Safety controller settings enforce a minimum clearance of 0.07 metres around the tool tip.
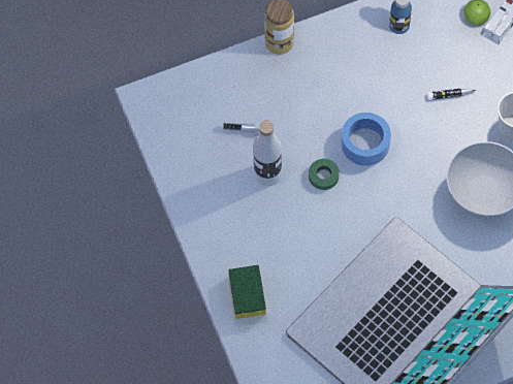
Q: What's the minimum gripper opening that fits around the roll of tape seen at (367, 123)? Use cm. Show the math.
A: Distance ≈ 368.8 cm
Edges: (342, 139), (390, 139)
Span in the image = 390 - 342 = 48 px
Focal length ≈ 1700 px
Physical span = distance * span in the image / focal length = 368.8 * 48 / 1700 = 10.4 cm
